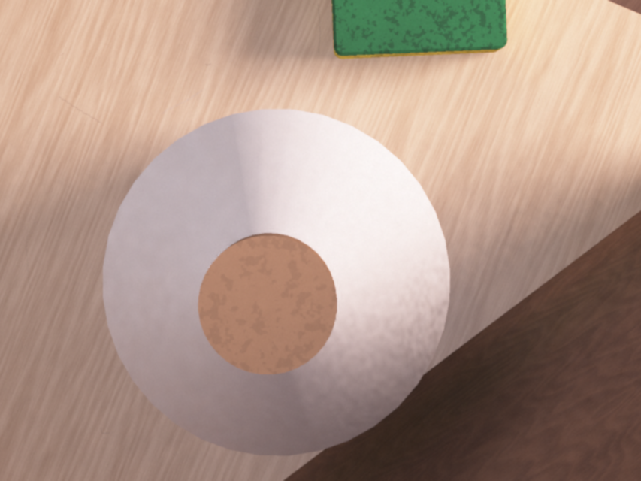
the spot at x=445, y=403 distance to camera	26 inches.
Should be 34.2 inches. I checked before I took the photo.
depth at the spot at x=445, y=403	34.2 inches.
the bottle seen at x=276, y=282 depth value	23.3 inches.
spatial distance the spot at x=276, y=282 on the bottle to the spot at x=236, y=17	16.6 inches.
